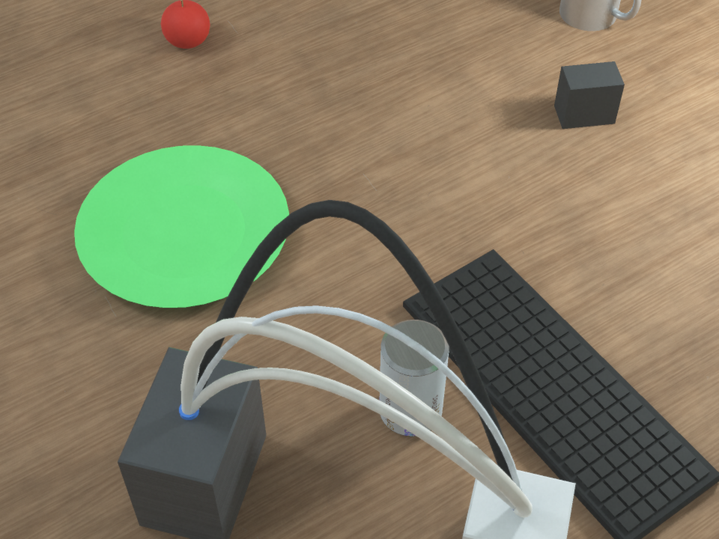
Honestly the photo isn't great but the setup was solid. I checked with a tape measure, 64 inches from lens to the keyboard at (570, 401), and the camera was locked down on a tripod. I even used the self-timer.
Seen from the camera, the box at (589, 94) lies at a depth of 76 inches.
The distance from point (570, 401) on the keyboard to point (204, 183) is 28 inches.
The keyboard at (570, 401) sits 64 inches from the camera.
